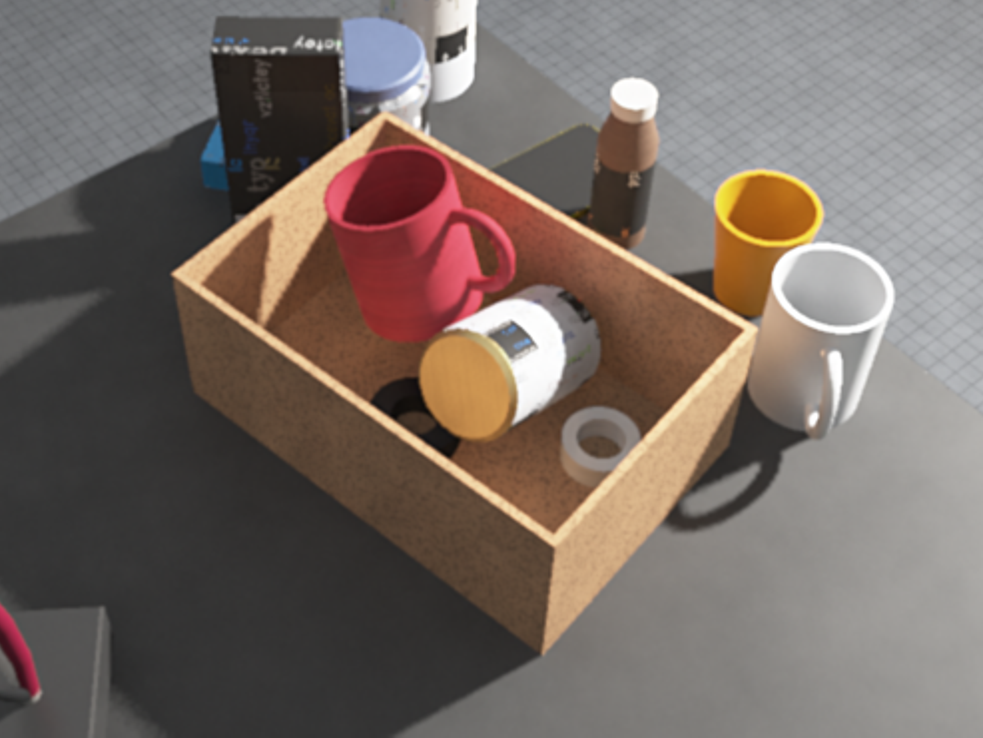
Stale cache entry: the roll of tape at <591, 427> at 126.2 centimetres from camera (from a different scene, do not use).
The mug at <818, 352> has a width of 7.1 centimetres.
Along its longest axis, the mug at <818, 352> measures 12.4 centimetres.
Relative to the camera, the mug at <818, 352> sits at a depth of 93.5 centimetres.
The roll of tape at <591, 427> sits 98.3 centimetres from the camera.
